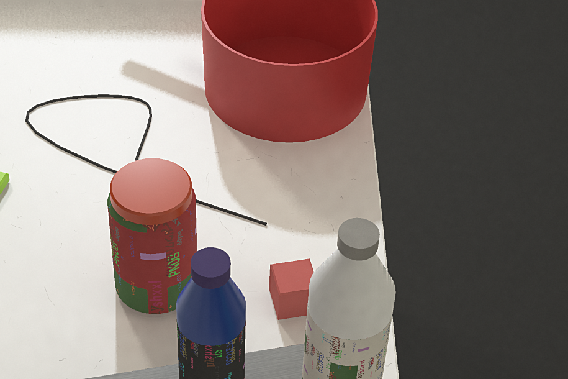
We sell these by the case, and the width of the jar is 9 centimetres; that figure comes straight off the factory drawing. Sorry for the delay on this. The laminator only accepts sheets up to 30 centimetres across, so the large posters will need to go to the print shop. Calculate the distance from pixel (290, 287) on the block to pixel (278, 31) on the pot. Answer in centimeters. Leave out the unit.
49.3
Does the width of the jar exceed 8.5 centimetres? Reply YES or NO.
YES.
